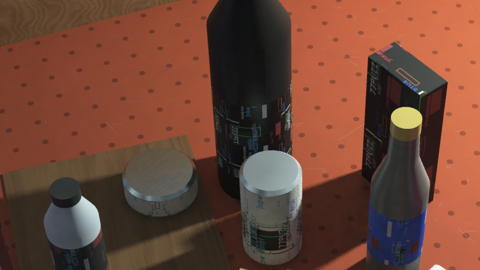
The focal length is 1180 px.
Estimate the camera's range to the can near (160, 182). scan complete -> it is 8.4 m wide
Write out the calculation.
8.4 m can't be right, so I'll go by the picture.
Real size ≈ 8.4 cm
Edges: (123, 187), (196, 176)
Size in pixels = √((196 − 123)² + (187 − 176)²) = 74 px
Depth = focal length × real size / size in pixels = 1180 × 8.4 / 74 = 133.9 cm
